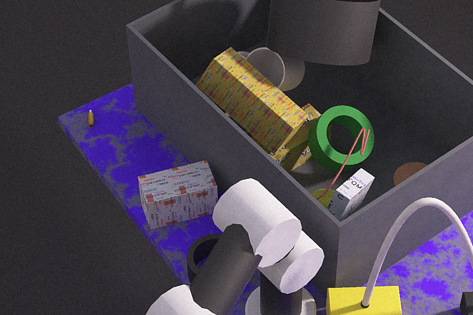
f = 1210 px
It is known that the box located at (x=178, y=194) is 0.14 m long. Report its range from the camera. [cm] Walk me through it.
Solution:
Actual span ≈ 14.0 cm, as given
Edge pixels: (141, 203), (216, 184)
Span in pixels = √((216 - 141)² + (203 - 184)²) = 77 px
Depth = focal length · actual span / span in pixels = 1210 · 14.0 / 77 = 220.0 cm
